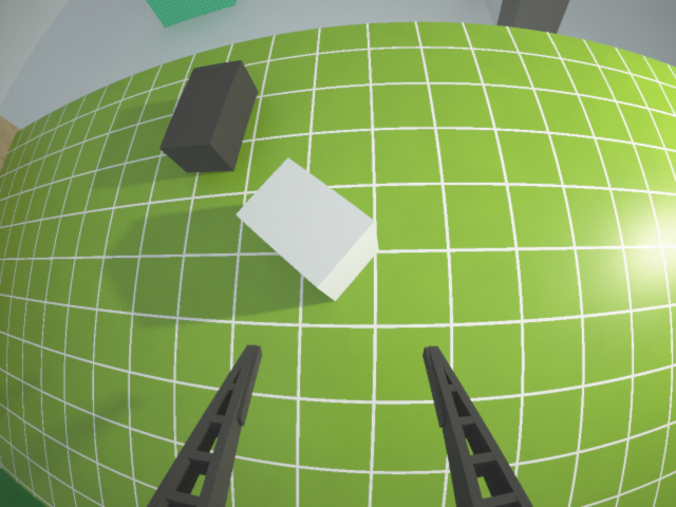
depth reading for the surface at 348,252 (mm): 185
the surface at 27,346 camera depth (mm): 281
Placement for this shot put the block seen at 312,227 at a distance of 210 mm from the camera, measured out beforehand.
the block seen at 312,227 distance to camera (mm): 210
